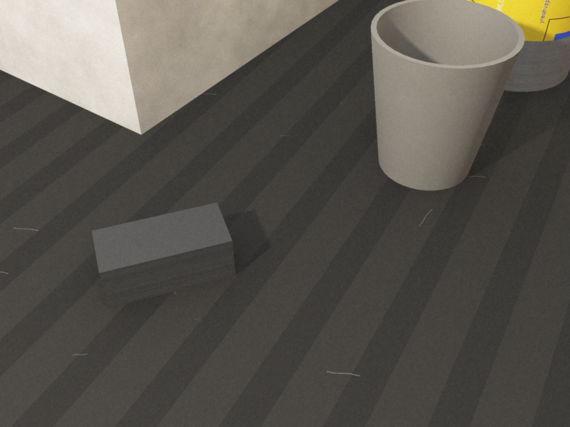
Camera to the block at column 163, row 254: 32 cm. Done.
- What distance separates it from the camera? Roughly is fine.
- 32 cm, going by the figure you gave.
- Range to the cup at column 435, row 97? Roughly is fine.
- 34 cm.
